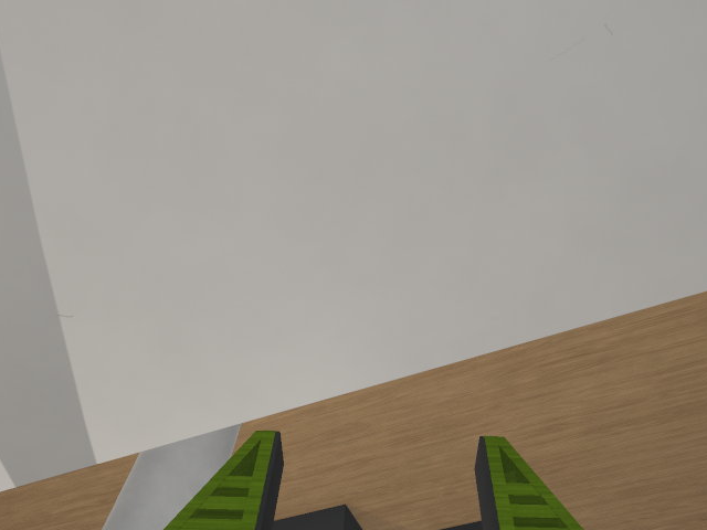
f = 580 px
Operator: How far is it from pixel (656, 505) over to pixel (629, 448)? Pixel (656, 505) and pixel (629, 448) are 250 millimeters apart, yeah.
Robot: 250 millimeters
